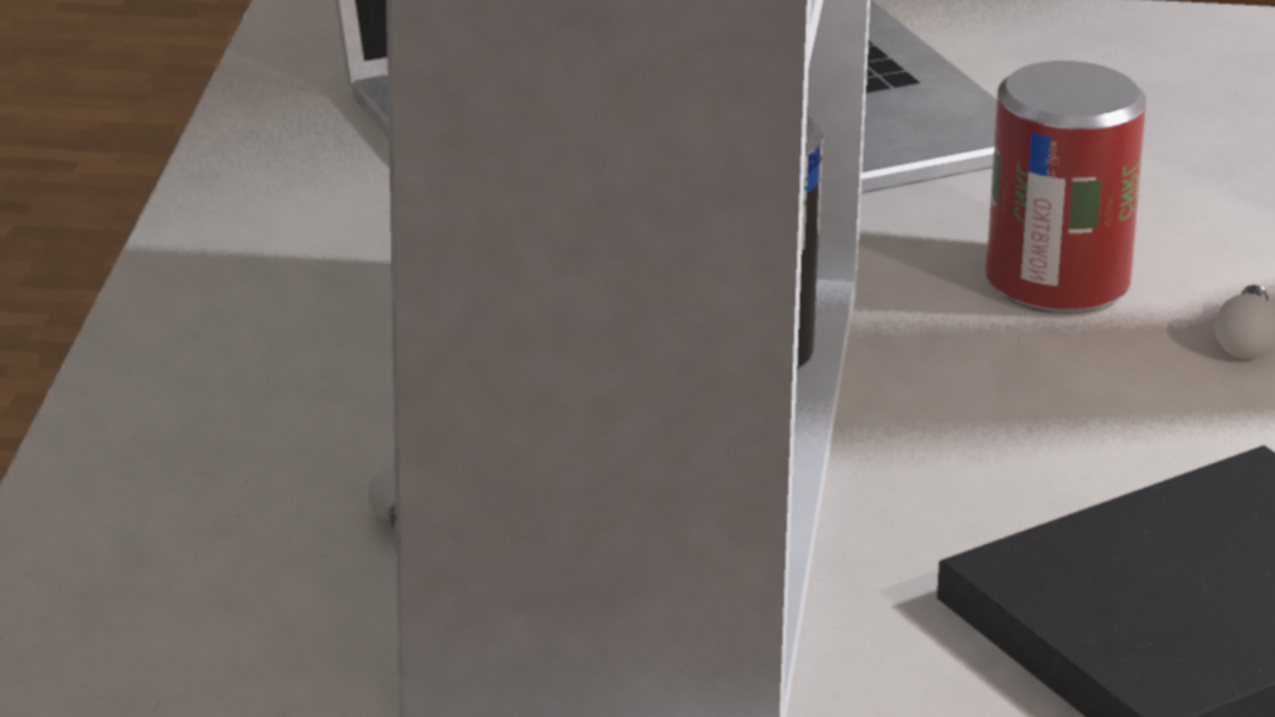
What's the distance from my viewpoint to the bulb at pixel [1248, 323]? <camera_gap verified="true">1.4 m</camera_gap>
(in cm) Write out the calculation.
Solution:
Depth ≈ 140.0 cm (your figure)
No estimate is needed, so the answer is 140.0 cm.
